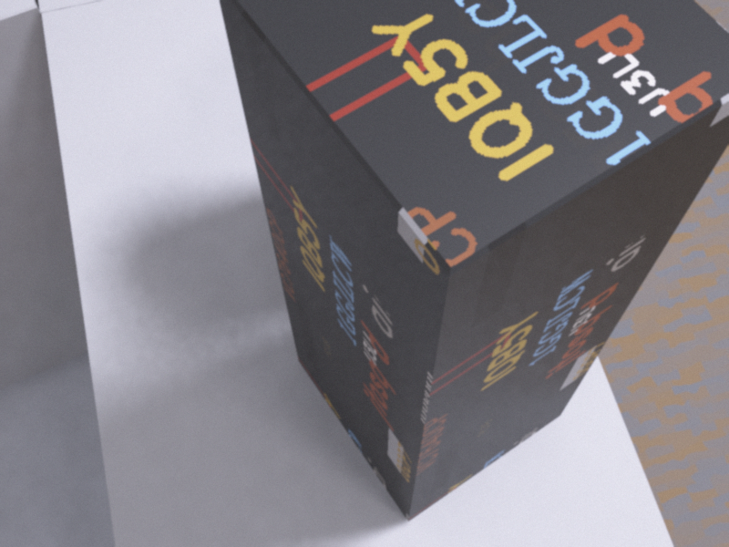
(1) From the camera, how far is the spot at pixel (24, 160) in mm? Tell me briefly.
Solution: 501 mm or so.
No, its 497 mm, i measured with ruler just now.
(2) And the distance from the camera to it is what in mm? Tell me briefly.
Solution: Based on your figure, 497 mm.
